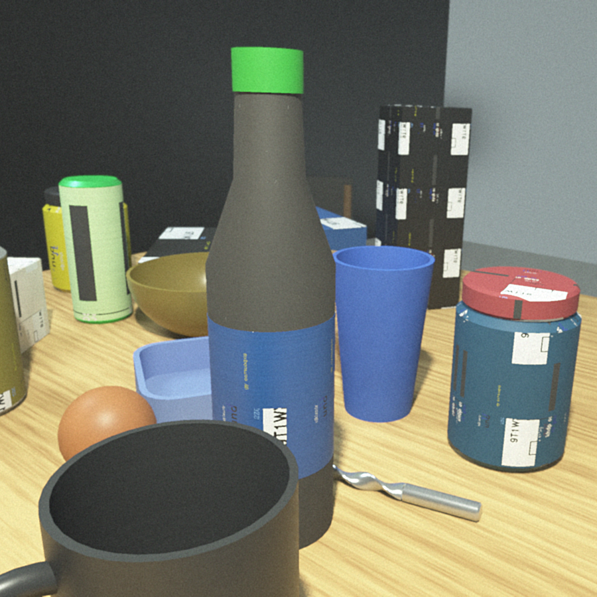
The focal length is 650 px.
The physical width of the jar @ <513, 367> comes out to 0.071m.
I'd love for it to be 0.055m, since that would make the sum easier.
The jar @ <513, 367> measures 0.071m across.
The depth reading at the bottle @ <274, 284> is 0.273m.
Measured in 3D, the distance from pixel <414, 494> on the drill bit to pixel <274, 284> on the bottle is 0.151m.
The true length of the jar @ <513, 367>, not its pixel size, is 0.124m.
